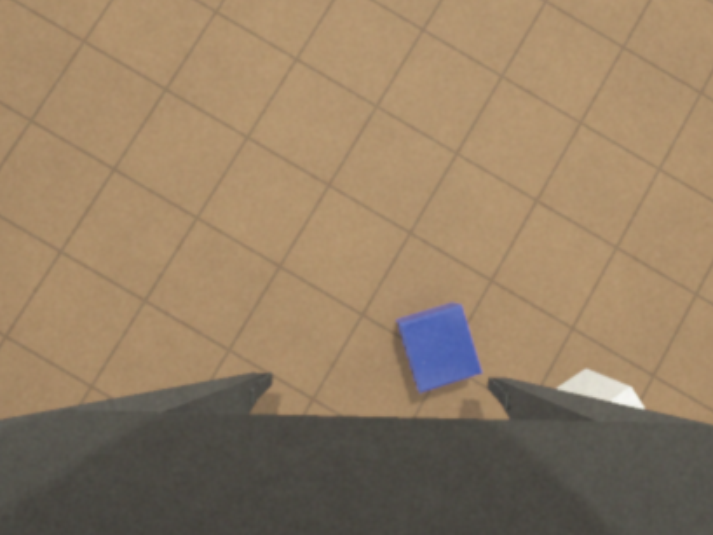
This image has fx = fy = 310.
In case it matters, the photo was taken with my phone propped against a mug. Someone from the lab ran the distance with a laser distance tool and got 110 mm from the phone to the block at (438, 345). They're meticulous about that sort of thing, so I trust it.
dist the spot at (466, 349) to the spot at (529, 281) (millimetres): 42
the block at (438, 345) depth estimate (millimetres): 110
